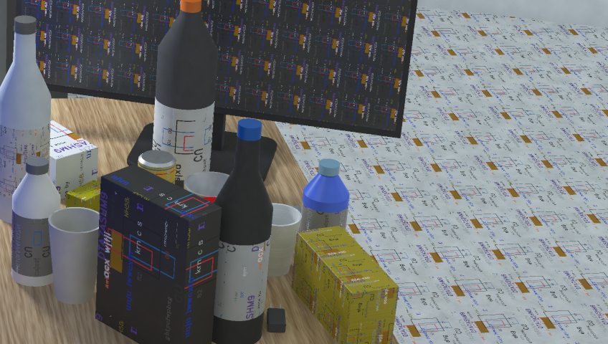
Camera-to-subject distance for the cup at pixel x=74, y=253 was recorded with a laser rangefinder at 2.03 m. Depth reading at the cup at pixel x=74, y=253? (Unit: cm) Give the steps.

Distance from the camera = 203.0 cm (as stated)
There's nothing to calculate: the depth is 203.0 cm.
